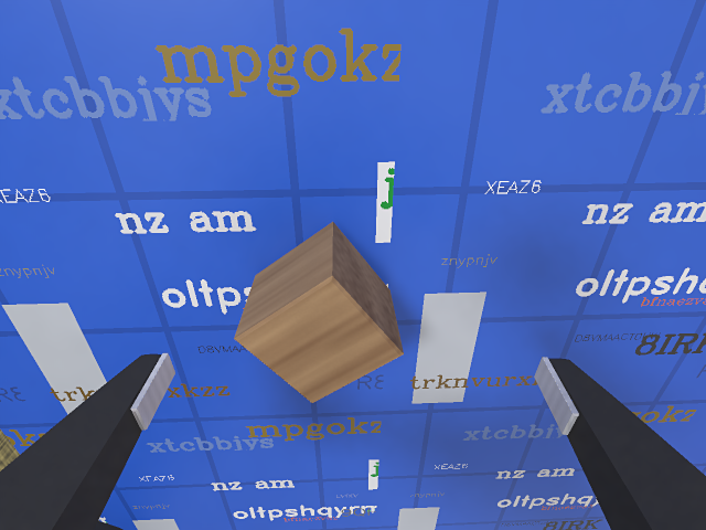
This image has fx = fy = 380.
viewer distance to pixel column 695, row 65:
10.5 cm
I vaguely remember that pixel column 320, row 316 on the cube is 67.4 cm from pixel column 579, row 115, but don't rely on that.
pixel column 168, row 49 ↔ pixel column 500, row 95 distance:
9.1 cm
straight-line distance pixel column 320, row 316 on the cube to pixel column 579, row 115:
9.6 cm
